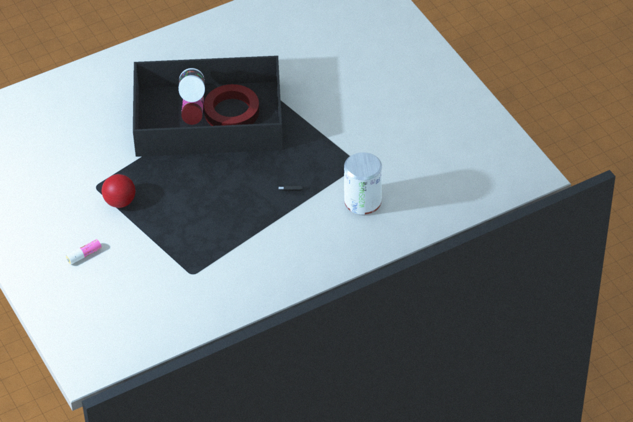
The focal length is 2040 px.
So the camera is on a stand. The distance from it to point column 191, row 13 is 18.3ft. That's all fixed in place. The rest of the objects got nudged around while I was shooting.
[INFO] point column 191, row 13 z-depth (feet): 18.3
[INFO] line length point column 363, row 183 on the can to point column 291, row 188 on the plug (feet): 0.6
